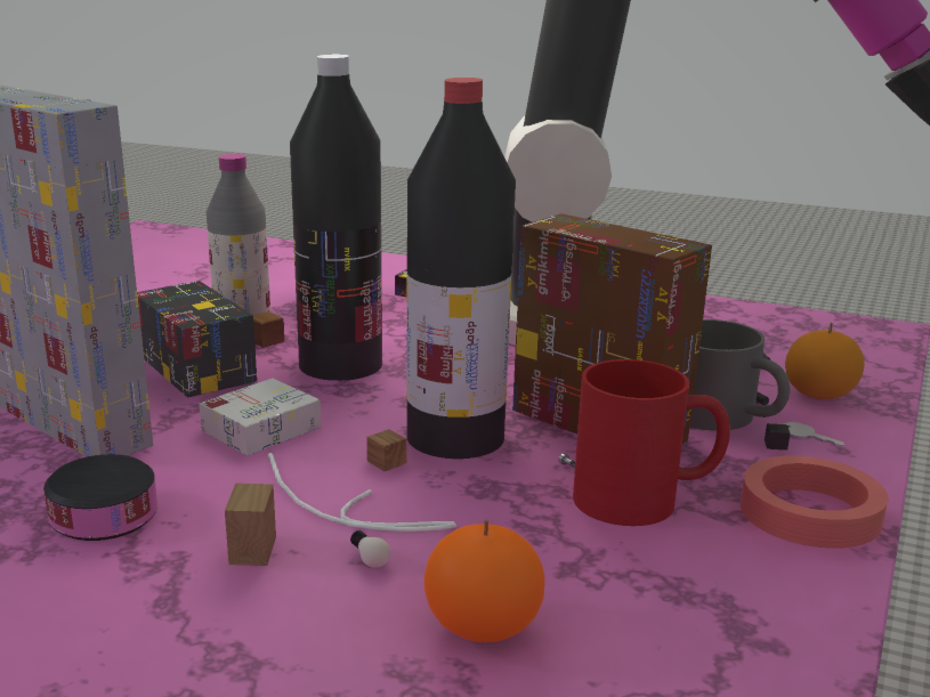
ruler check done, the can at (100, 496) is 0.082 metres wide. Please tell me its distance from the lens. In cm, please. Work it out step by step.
Real size = 8.2 cm (as stated)
Endpoints: (45, 505), (155, 489)
Size in the image = sqrt((155 - 45)^2 + (505 - 489)^2) = 111 px
Focal length: about 1080 px
Depth = focal length * real size / size in the image = 1080 * 8.2 / 111 = 79.8 cm
